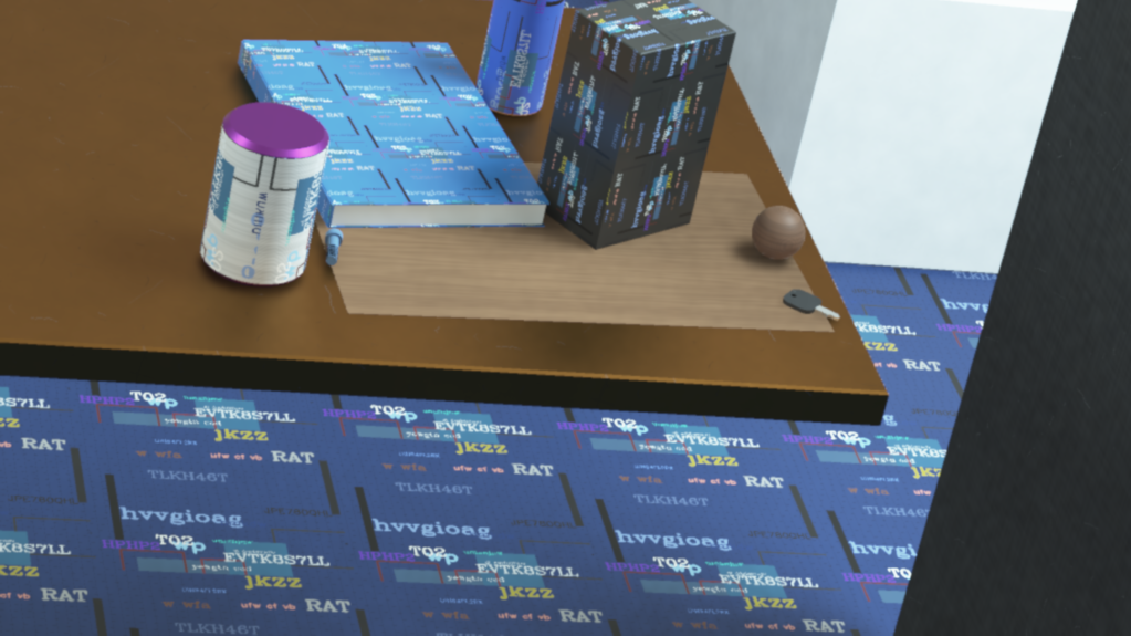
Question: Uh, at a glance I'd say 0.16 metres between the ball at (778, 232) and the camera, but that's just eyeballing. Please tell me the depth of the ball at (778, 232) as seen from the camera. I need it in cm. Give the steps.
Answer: Actual size ≈ 3.8 cm
Edges: (752, 232), (804, 232)
Size in the image = 804 − 752 = 52 px
Focal length ≈ 3770 px
Distance from the camera = focal length × actual size ÷ size in the image = 3770 × 3.8 ÷ 52 = 275.5 cm
